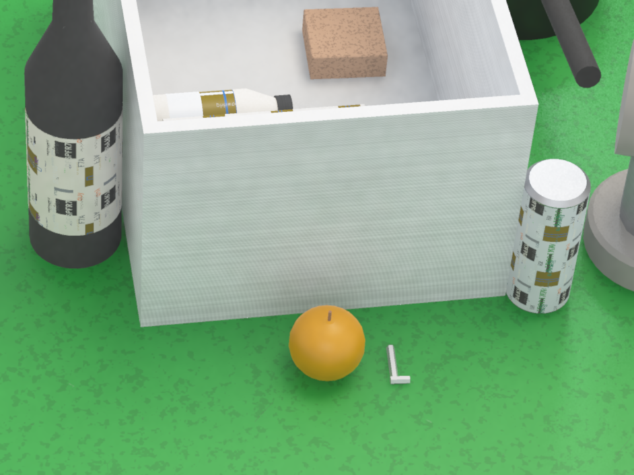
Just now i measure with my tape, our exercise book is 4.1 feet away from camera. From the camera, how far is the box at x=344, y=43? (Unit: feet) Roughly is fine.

7 feet

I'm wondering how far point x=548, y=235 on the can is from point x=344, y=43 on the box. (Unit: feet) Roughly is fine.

1 foot

